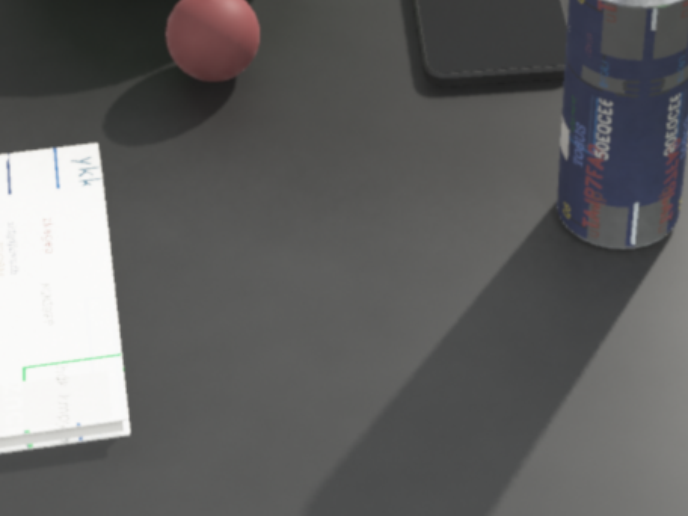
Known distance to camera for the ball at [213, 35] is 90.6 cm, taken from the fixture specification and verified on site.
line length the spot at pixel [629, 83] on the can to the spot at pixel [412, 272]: 12.7 cm
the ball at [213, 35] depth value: 90.6 cm
